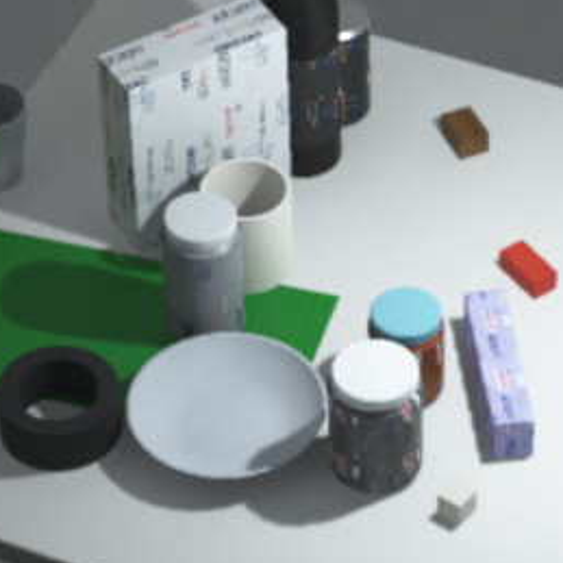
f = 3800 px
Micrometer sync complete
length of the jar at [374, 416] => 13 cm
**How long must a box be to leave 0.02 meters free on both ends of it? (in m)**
0.17 meters

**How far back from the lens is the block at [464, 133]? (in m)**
3.5 meters

